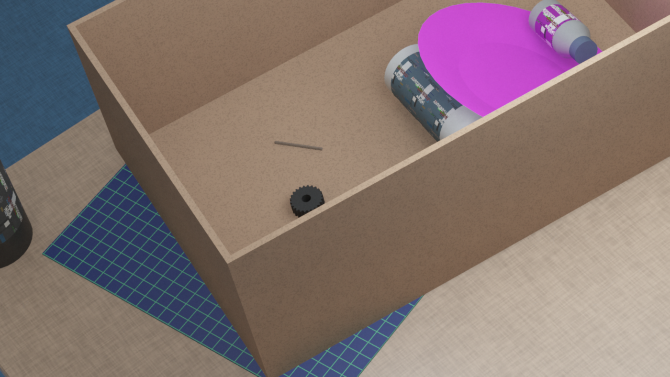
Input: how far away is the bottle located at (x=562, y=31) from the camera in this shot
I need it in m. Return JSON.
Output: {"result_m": 2.28}
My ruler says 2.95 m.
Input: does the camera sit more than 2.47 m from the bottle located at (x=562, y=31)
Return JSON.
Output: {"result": true}
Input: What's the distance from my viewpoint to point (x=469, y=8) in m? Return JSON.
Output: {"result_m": 3.03}
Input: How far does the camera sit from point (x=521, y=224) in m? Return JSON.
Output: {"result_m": 2.83}
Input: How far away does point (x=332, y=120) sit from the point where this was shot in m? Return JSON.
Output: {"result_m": 3.05}
